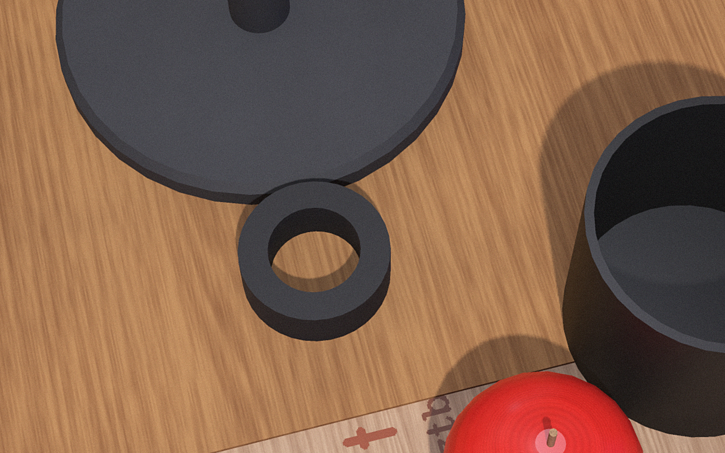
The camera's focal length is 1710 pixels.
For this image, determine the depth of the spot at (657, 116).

Estimated at 54.1 cm.

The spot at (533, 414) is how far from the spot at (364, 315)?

It comes to 8.9 cm.

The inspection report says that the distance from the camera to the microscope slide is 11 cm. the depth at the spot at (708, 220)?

Its depth is about 60.5 cm.

